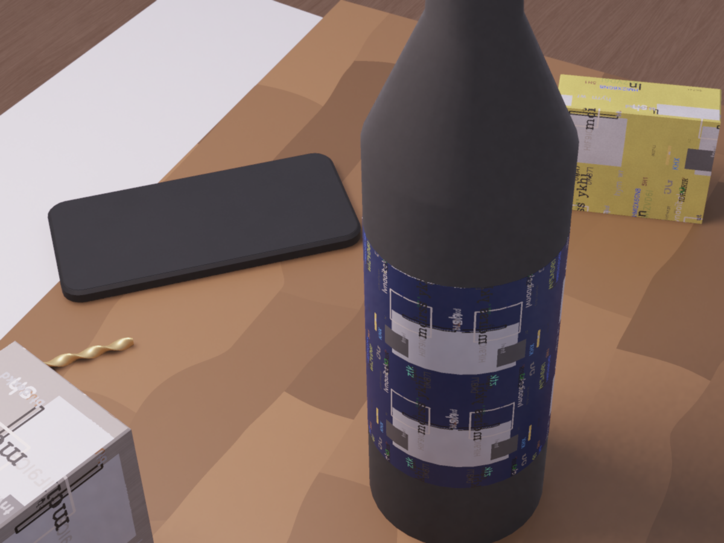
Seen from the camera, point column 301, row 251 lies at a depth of 72.3 cm.
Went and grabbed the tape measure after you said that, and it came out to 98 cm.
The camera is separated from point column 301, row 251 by 98 cm.
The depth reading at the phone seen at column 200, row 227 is 99.5 cm.
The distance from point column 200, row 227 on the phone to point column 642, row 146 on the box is 31 cm.
